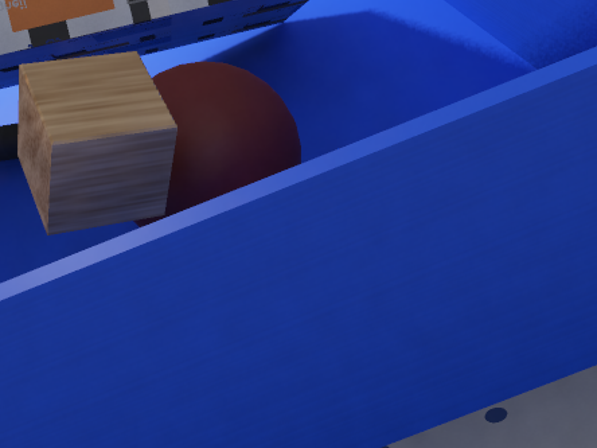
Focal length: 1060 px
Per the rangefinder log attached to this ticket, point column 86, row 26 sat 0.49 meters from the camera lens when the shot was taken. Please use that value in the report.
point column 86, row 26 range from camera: 0.49 meters
